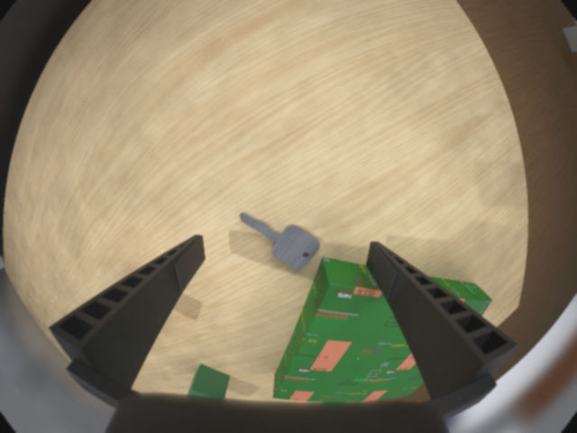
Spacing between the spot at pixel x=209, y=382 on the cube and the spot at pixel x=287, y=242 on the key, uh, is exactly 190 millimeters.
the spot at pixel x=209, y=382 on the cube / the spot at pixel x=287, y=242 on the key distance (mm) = 190
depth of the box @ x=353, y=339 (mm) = 130
